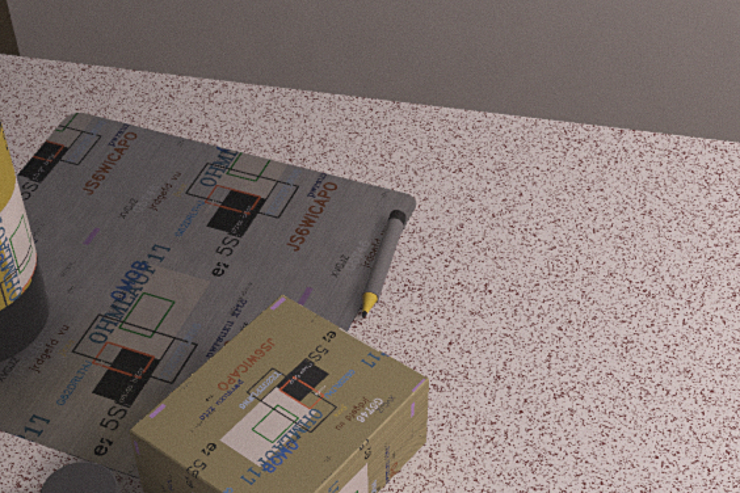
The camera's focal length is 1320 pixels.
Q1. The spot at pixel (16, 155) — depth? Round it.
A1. approximately 36 inches

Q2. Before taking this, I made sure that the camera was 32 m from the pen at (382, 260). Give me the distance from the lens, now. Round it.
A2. Roughly 32 inches. The 32 m figure must have the wrong number or unit.

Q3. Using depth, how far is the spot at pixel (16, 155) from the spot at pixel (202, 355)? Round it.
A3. approximately 9 inches

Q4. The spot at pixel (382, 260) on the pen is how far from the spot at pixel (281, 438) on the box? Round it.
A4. approximately 7 inches

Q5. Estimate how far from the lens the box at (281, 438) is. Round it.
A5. approximately 26 inches

